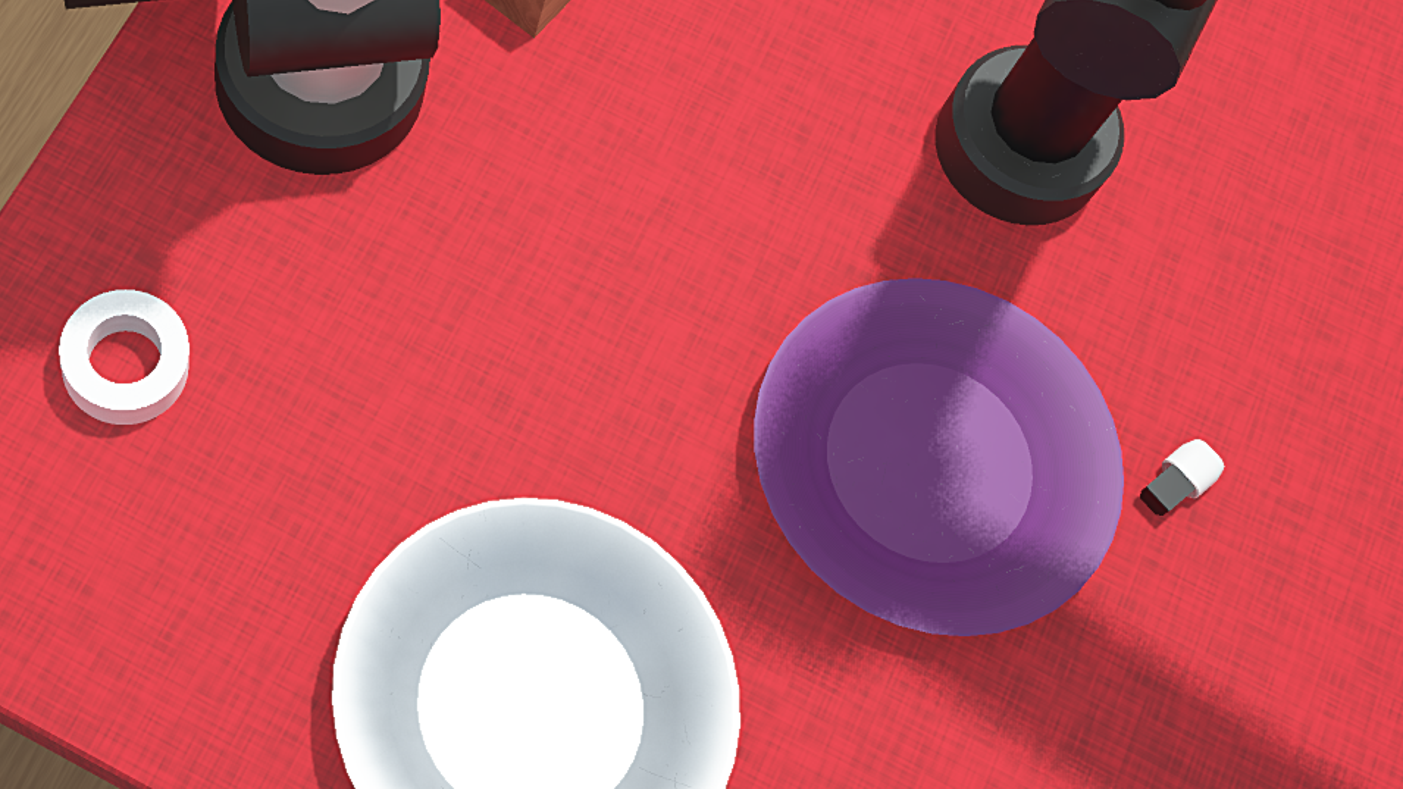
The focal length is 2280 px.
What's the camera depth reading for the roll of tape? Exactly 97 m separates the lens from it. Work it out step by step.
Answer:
97 m can't be right, so I'll go by the picture.
Physical size ≈ 5.4 cm
Opposite edges: (60, 357), (188, 357)
Size in the image = 188 - 60 = 128 px
Depth = focal length × physical size / size in the image = 2280 × 5.4 / 128 = 96.2 cm
